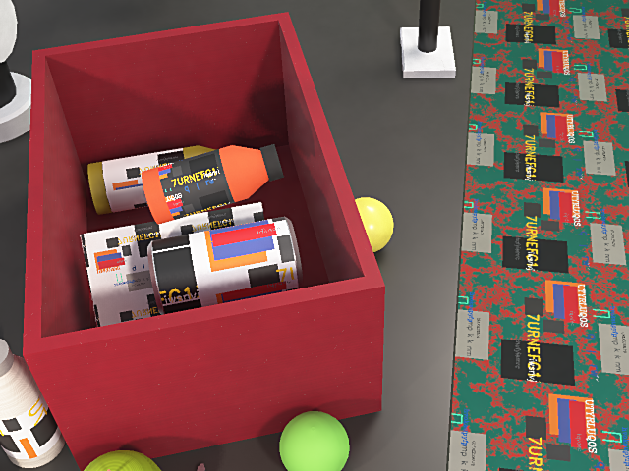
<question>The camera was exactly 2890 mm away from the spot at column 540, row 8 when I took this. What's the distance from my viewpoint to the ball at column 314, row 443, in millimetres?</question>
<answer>718</answer>
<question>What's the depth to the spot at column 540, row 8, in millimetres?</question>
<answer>2890</answer>
